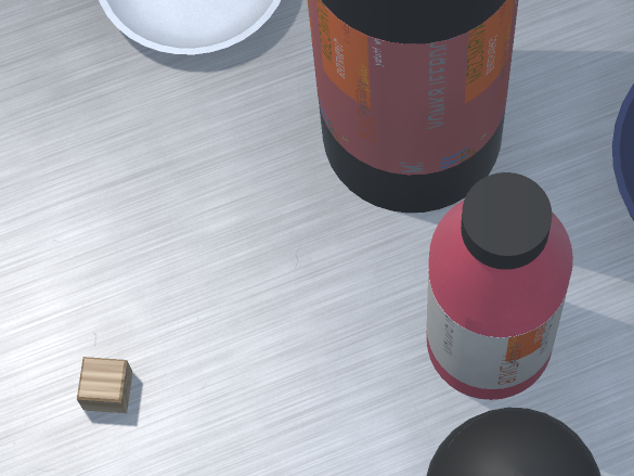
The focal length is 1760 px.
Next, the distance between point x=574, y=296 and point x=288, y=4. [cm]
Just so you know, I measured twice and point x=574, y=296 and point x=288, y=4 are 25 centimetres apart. Using the given value, 25 centimetres.
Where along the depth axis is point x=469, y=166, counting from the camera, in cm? 97.5 centimetres from the camera.
